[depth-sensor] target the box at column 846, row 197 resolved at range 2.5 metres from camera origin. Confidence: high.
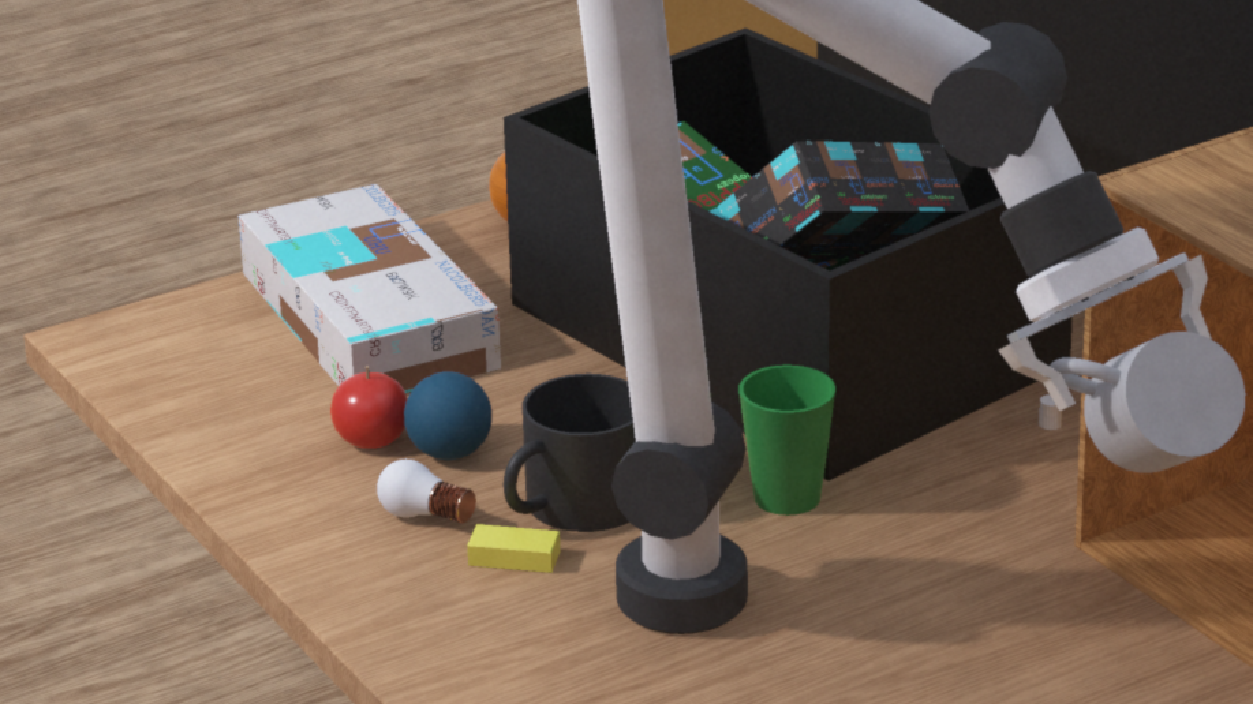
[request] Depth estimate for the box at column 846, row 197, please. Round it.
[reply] The depth is 2.5 metres.
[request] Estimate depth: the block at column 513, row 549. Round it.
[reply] It's 2.4 metres away.
